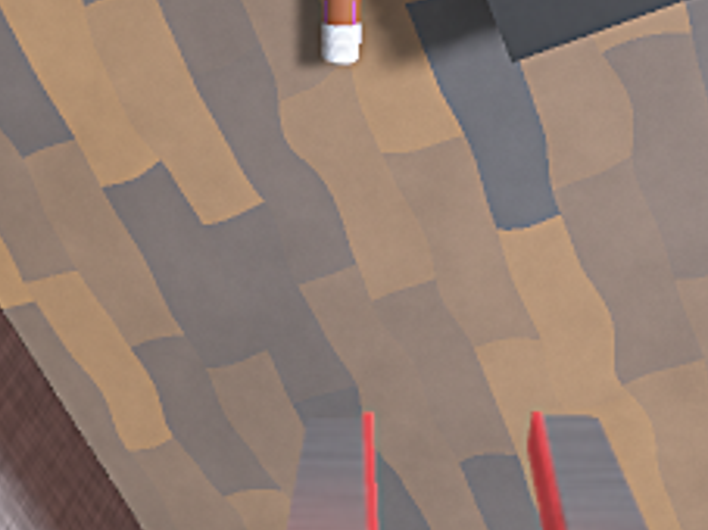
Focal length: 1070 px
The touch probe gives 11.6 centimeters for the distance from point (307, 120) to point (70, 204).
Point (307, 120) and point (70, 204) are 11.6 centimeters apart.
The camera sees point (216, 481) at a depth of 53.8 centimeters.
